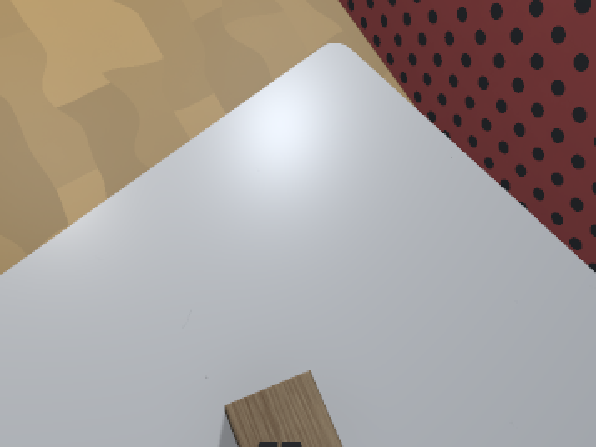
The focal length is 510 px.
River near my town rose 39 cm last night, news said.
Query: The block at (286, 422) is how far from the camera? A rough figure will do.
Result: It's roughly 21 cm from the lens.
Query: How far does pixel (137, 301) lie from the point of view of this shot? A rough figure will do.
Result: Its depth is about 26 cm.
